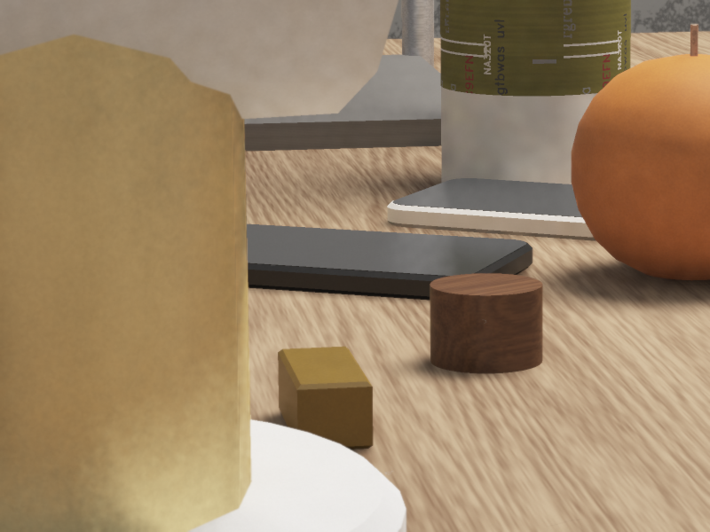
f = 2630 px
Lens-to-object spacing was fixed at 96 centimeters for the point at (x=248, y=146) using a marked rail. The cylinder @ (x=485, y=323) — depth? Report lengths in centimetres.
60.8 centimeters.
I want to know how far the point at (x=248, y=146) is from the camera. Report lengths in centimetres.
96 centimeters.
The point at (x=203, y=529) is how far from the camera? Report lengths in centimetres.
38.9 centimeters.
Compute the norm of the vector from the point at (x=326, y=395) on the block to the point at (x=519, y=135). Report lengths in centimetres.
32.1 centimeters.
